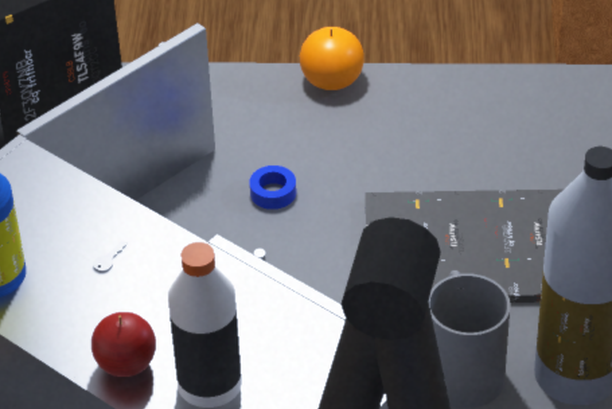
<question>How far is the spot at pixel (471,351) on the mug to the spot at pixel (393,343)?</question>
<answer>That's roughly 0.56 metres.</answer>
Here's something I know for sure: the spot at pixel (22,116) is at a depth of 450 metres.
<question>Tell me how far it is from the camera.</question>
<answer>About 2.23 metres, going by the photo. Is 450 metres a typo?</answer>
